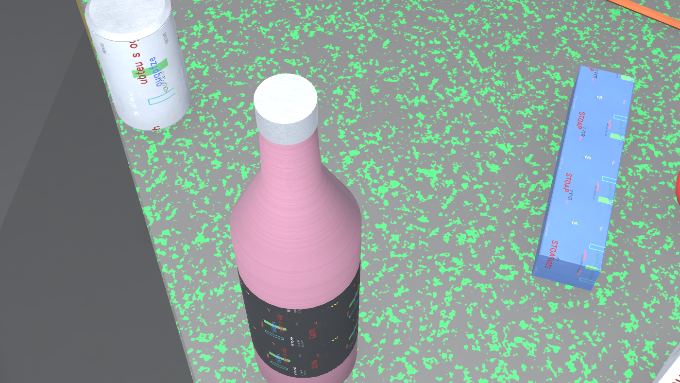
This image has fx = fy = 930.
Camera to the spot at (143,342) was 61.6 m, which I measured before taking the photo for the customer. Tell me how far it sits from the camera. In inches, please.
61.6 m can't be right. It looks like about 61.6 inches.
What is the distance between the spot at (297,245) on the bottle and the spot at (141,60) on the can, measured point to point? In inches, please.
~11.3 inches
